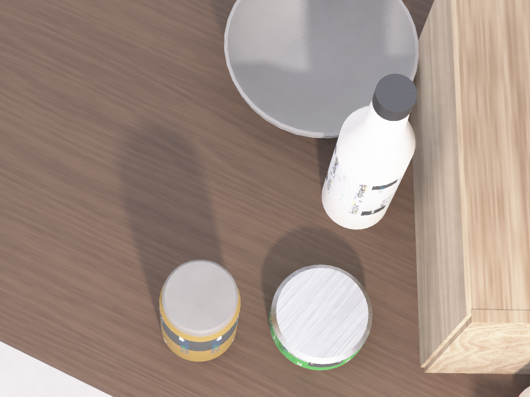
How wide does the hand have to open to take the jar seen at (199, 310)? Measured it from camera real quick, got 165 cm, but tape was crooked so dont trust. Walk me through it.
Distance ≈ 99.3 cm
Edges: (160, 310), (239, 310)
Apparent size = 239 - 160 = 79 px
Focal length ≈ 1270 px
True size = distance × apparent size / focal length = 99.3 × 79 / 1270 = 6.2 cm
